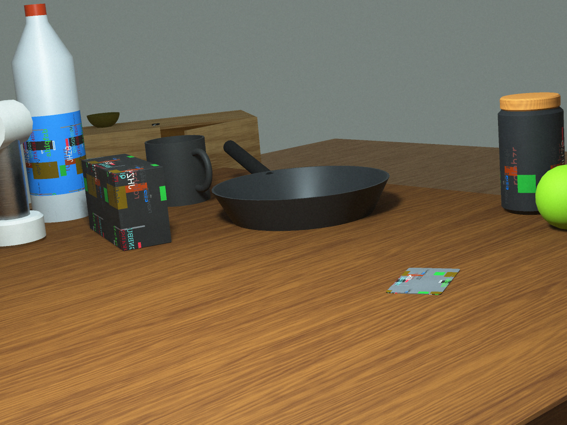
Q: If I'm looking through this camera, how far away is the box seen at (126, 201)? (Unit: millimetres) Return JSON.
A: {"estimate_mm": 1167}
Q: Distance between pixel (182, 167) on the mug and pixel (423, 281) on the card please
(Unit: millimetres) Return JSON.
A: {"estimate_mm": 577}
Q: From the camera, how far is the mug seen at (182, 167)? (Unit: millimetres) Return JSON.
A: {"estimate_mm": 1420}
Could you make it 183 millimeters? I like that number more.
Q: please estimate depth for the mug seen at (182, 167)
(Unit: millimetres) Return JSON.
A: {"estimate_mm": 1420}
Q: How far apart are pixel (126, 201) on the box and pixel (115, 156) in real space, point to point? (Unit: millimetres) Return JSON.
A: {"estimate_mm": 159}
